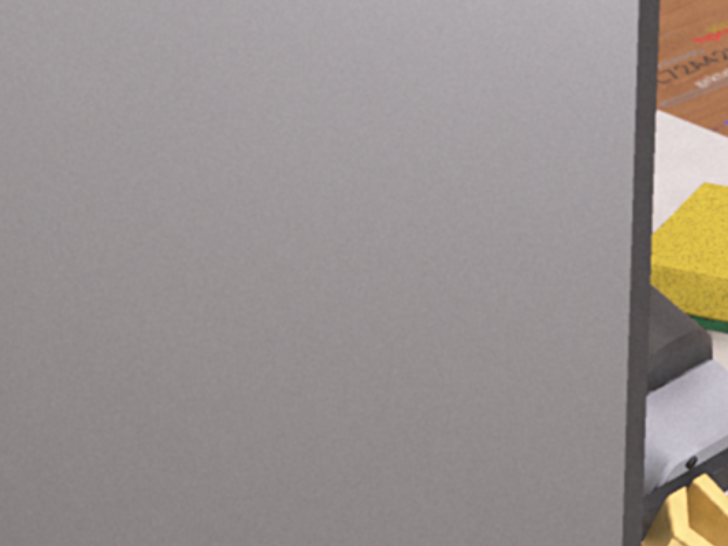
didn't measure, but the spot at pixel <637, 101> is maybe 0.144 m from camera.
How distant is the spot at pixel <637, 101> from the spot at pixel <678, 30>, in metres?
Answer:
Around 2.905 m.
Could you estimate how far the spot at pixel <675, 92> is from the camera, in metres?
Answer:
Approximately 3.417 m.
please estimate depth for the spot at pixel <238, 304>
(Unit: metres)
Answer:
Depth: 0.807 m.
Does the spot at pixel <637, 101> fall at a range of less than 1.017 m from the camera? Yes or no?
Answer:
Yes.
